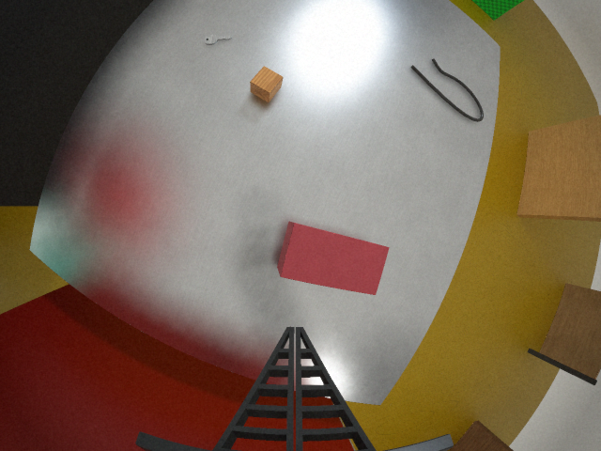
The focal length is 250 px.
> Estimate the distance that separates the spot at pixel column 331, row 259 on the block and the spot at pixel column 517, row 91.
About 211.9 cm.
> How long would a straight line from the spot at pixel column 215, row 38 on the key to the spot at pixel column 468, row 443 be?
About 280.1 cm.
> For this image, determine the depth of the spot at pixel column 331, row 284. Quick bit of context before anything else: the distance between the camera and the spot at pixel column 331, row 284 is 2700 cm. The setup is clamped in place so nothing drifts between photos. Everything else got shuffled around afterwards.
About 27.8 cm, going by the photo. Is 2700 cm a typo?
